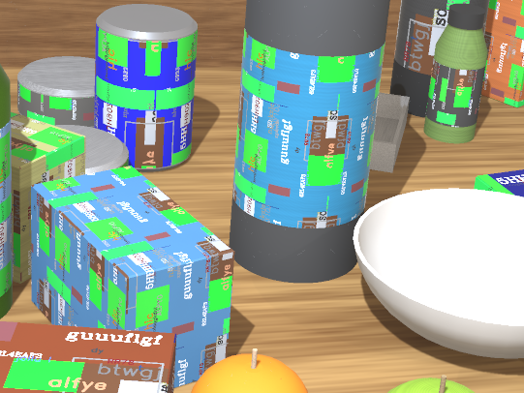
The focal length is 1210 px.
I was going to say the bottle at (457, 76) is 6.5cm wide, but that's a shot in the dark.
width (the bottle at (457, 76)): 4.2cm
